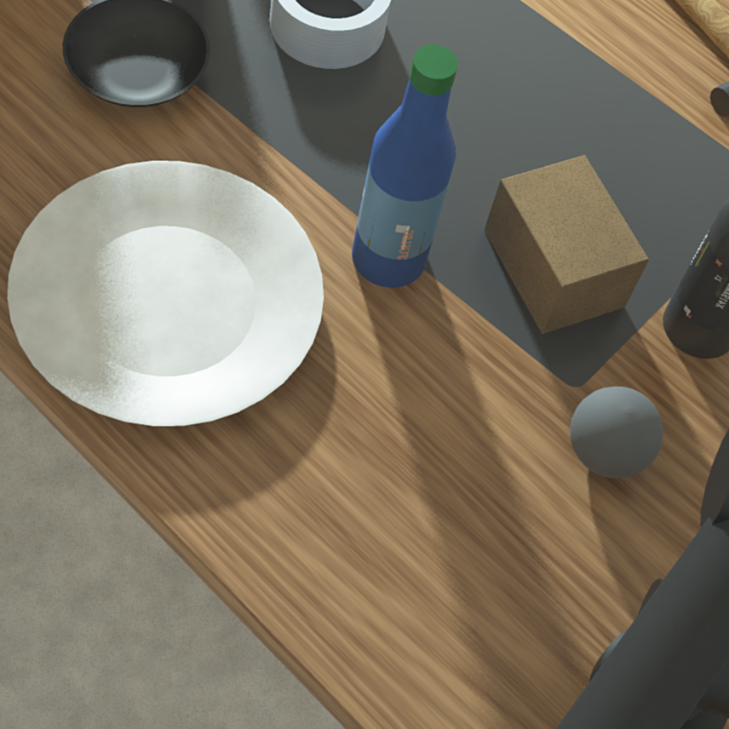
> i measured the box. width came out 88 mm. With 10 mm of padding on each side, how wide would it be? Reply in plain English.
Going by the figure you gave, it's 108 mm.
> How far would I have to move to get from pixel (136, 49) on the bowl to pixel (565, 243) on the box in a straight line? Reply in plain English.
364 mm
